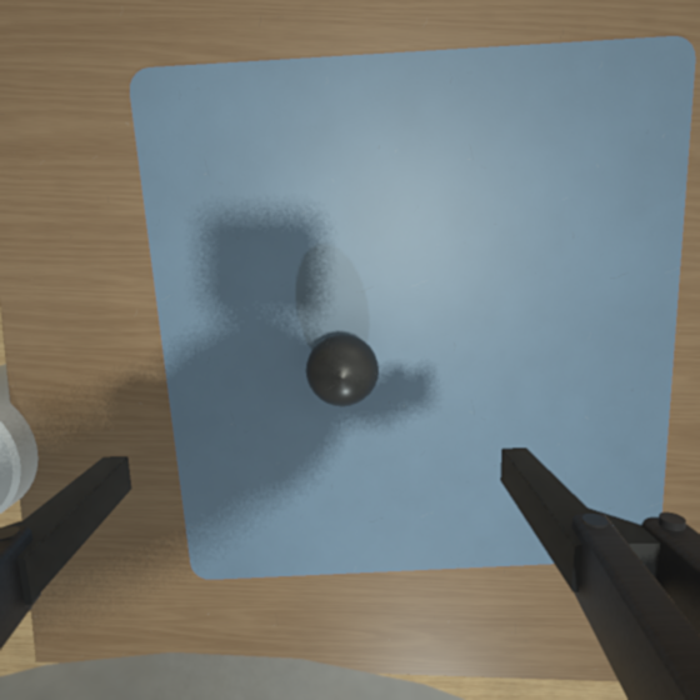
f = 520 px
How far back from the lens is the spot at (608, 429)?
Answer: 33 cm
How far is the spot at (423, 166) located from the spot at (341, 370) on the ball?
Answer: 13 cm
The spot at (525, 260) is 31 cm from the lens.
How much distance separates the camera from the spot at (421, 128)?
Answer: 30 cm
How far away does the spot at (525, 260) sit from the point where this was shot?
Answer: 31 cm
